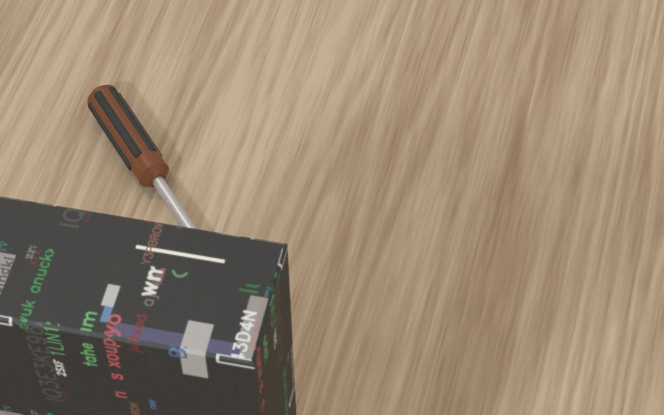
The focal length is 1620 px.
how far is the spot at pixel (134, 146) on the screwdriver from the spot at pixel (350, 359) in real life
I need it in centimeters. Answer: 11.9
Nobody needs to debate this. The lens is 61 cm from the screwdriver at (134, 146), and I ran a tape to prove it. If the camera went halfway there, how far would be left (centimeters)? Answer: 30.5
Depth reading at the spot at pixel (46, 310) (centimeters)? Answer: 37.3
